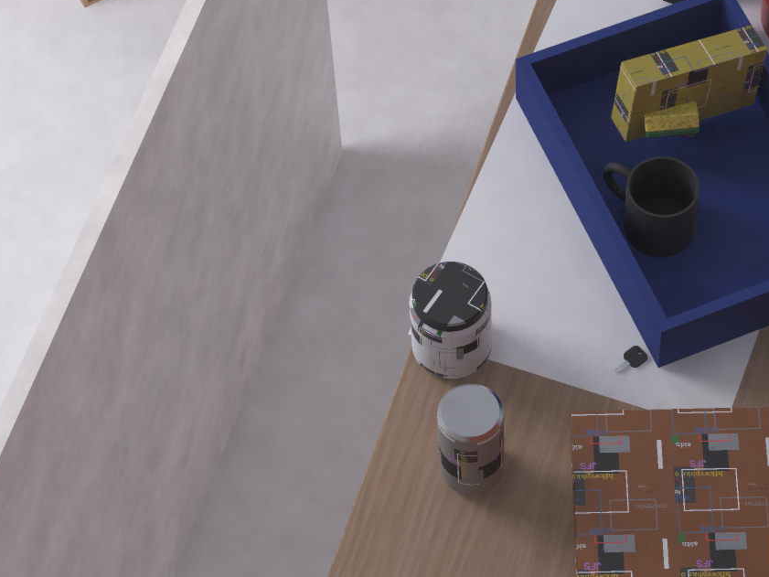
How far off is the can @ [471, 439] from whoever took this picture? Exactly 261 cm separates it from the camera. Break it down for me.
Depth = 261.0 cm (given)
So the depth is 261.0 cm.
